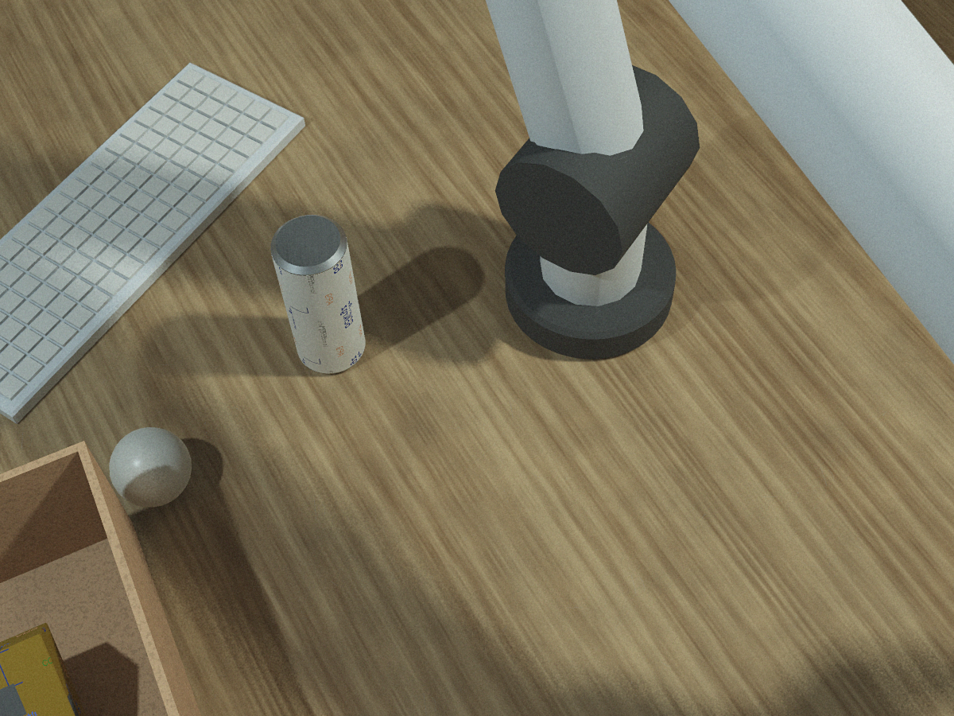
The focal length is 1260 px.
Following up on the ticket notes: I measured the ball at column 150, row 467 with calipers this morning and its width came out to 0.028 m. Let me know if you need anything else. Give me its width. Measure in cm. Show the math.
Real size ≈ 2.8 cm (given)
So the width is 2.8 cm.
